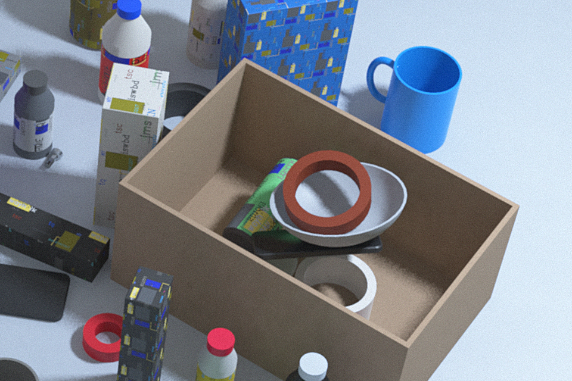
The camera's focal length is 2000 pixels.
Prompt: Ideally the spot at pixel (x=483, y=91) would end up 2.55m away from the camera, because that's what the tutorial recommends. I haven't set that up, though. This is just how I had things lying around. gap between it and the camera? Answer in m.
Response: Maybe 2.66m.

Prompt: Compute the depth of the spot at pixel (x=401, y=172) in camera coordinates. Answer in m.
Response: Close to 2.37m.

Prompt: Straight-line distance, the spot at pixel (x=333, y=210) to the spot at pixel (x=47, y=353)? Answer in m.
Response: The distance is about 0.37m.

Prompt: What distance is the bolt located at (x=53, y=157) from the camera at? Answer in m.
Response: Somewhere near 2.47m.

